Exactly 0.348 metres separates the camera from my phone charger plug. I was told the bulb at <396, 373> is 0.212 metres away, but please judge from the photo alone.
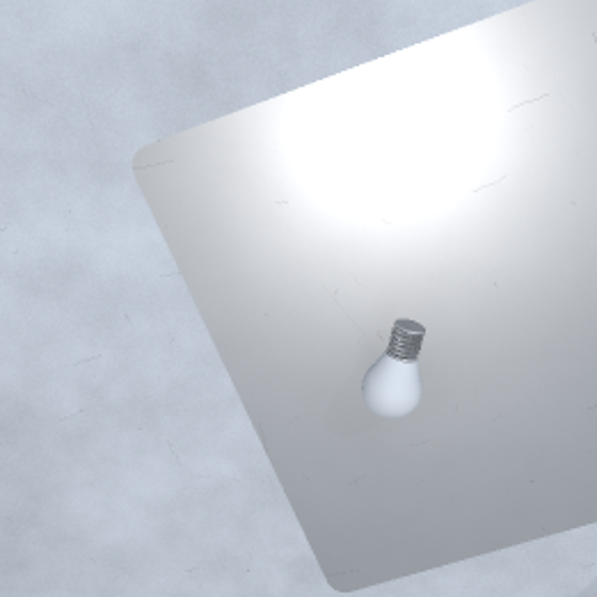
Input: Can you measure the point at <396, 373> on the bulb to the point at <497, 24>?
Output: Going straight from the point at <396, 373> on the bulb to the point at <497, 24> covers 0.123 metres.
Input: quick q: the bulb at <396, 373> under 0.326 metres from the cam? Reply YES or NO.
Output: YES.
